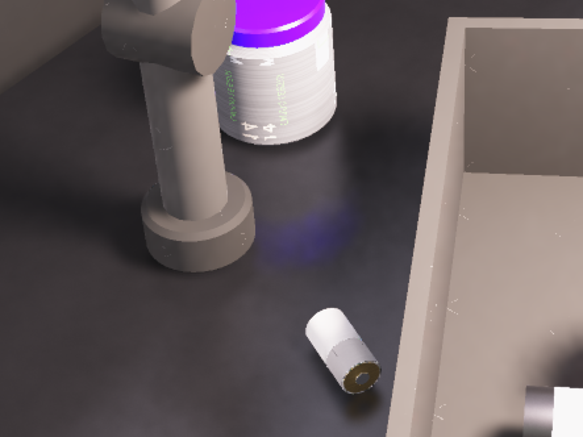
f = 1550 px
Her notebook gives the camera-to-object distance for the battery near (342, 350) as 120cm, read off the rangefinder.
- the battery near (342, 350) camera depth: 120cm.
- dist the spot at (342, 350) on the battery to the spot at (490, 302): 14.3cm.
